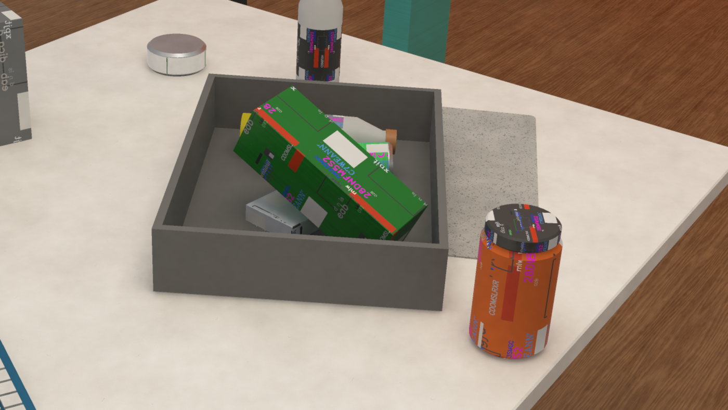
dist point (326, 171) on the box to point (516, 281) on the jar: 10 inches
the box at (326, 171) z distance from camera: 51.9 inches
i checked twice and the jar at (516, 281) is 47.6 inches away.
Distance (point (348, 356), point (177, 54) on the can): 28.3 inches
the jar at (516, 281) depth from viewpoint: 47.6 inches
